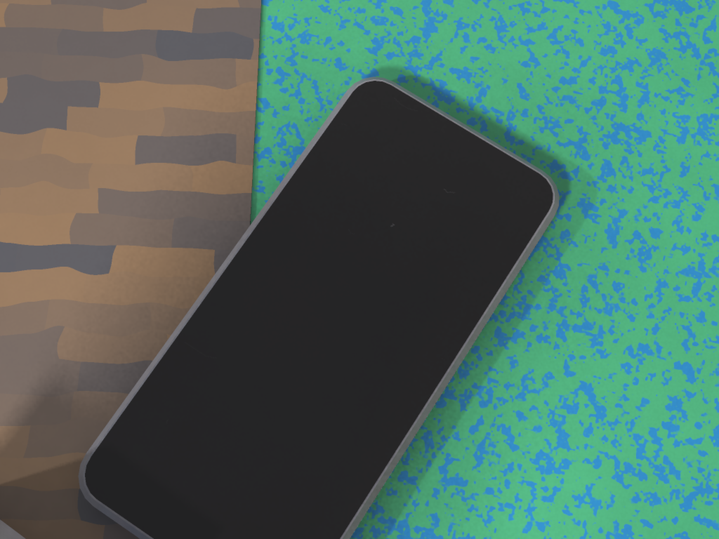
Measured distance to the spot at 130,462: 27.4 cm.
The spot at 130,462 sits 27.4 cm from the camera.
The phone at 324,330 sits 28.4 cm from the camera.
